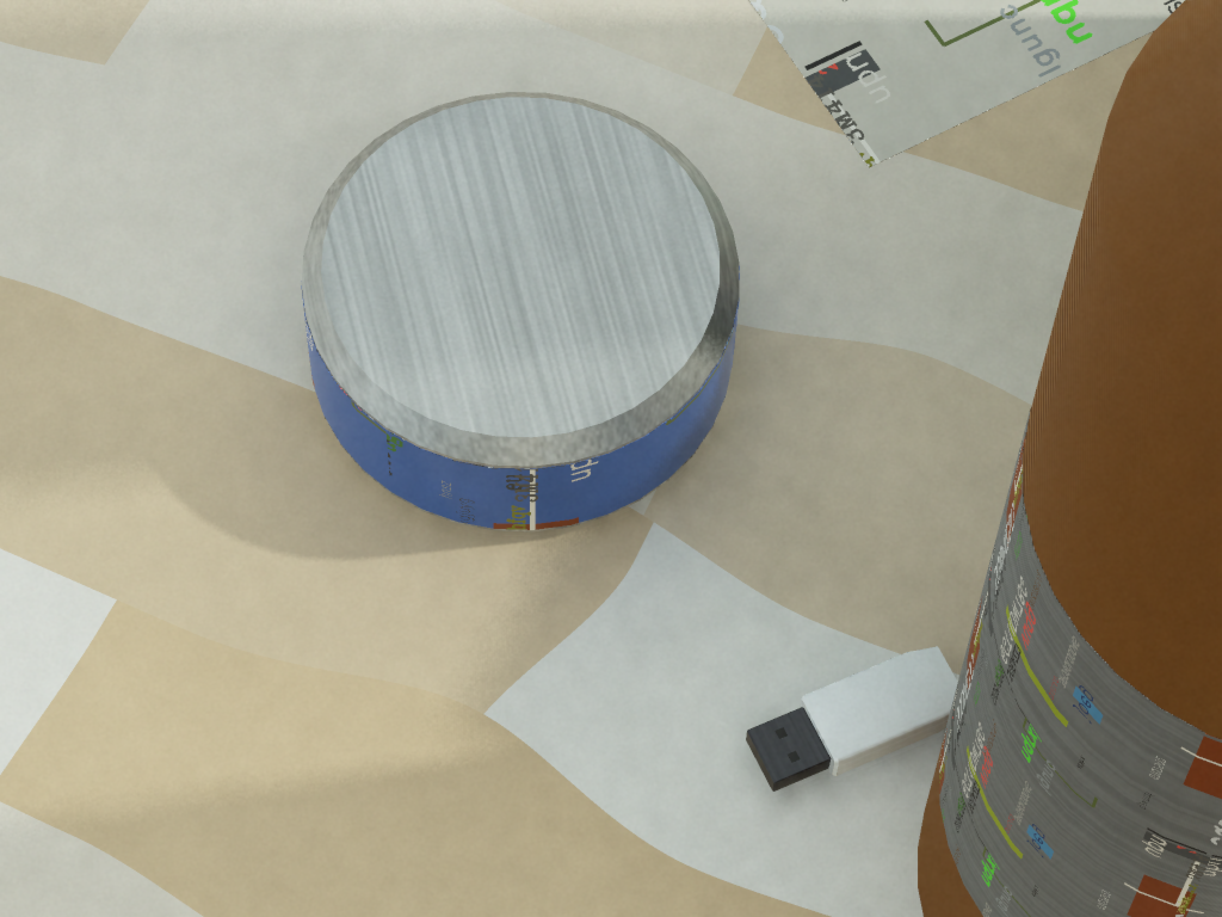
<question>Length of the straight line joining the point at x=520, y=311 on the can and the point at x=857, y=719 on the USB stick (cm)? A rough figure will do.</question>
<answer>10 cm</answer>
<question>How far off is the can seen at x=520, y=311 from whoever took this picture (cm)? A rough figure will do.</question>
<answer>65 cm</answer>
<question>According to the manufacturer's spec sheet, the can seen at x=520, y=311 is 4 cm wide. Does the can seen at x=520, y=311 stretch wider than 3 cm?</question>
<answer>yes</answer>
